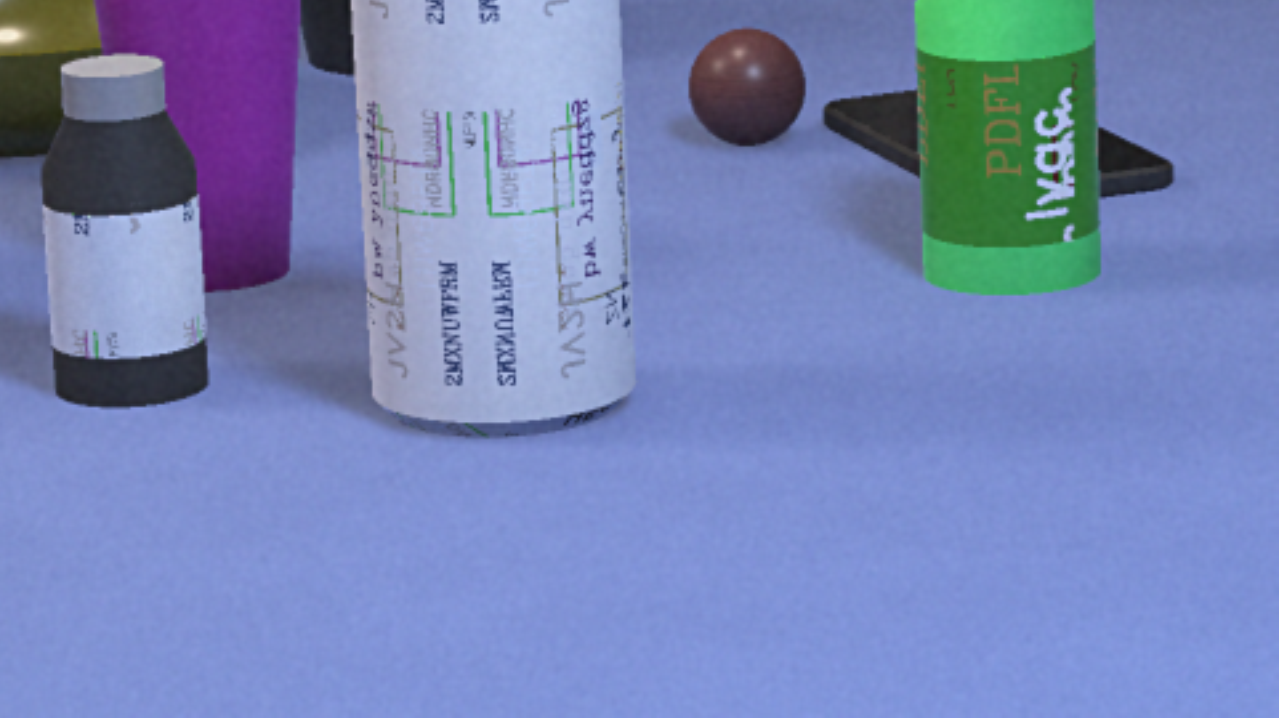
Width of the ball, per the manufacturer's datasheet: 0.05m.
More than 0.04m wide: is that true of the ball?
Yes.

